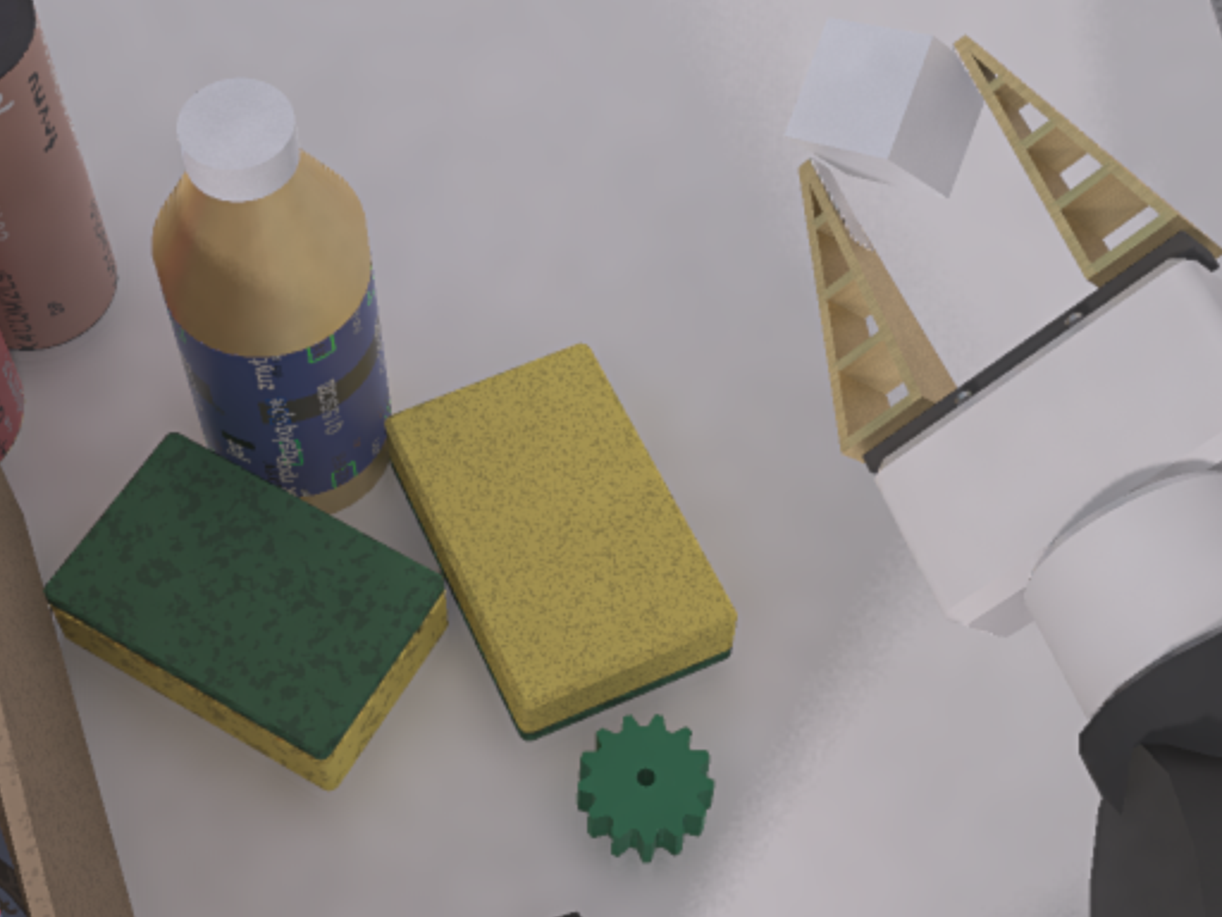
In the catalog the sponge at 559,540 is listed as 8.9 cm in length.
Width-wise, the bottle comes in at 4.6 cm.
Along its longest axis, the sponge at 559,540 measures 8.9 cm.
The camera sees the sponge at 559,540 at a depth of 49.5 cm.
